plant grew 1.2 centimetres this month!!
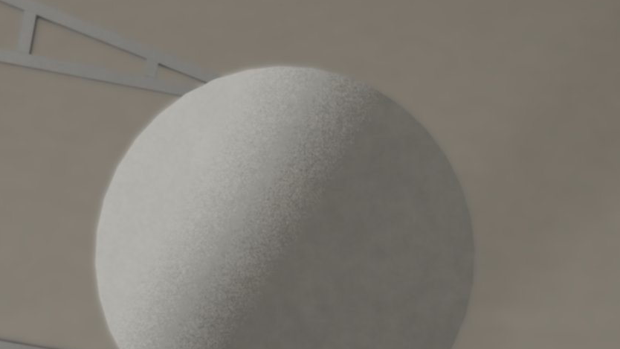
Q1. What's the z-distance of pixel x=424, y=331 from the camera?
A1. 23 centimetres

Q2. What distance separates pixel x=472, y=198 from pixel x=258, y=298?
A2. 235 centimetres

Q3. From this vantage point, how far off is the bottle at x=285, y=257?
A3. 22 centimetres

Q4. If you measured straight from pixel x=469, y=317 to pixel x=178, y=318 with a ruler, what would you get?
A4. 205 centimetres

